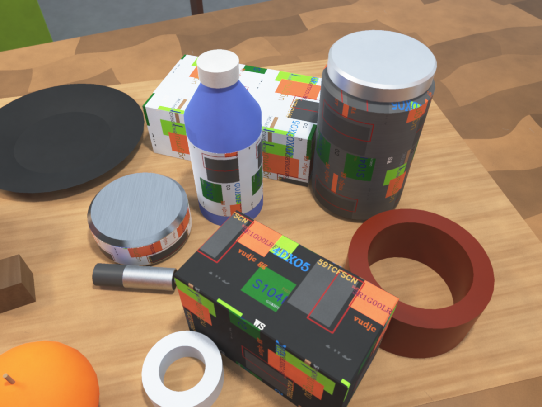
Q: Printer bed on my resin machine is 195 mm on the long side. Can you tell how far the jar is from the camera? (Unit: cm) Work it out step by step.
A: True size ≈ 8.4 cm
Edges: (318, 108), (418, 140)
Size in pixels = √((418 − 318)² + (140 − 108)²) = 105 px
Focal length ≈ 460 px
Distance = focal length × true size ÷ size in pixels = 460 × 8.4 ÷ 105 = 36.8 cm
